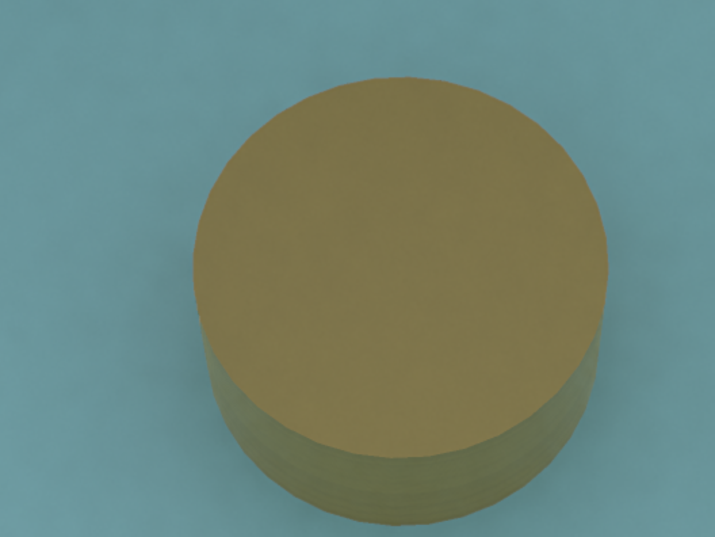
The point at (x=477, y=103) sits 33.2 cm from the camera.
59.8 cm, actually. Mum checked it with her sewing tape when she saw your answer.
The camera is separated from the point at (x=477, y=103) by 59.8 cm.
